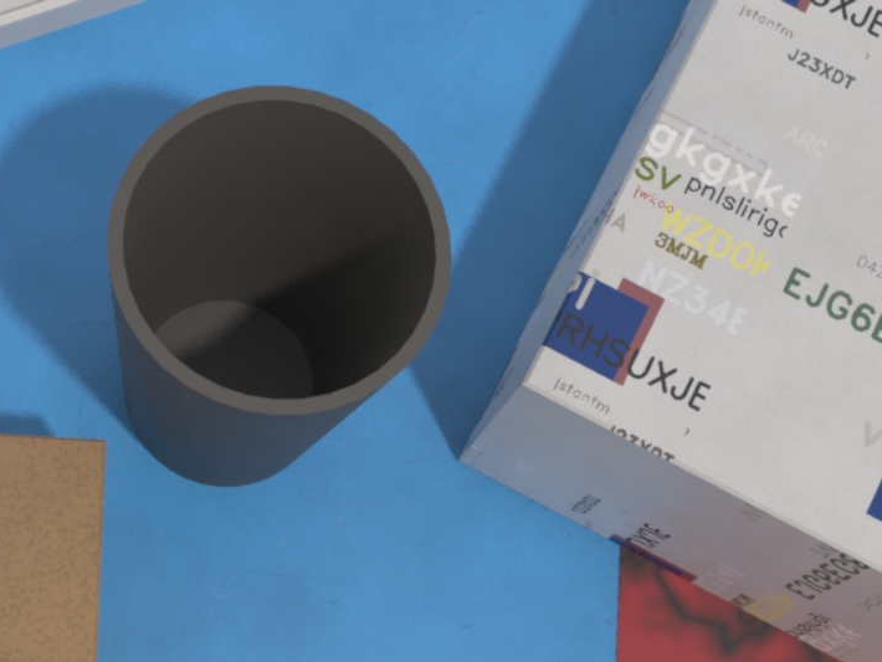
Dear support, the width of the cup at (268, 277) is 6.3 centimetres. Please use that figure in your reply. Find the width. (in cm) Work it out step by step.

True size = 6.3 cm (your figure)
No estimate is needed, so the answer is 6.3 cm.
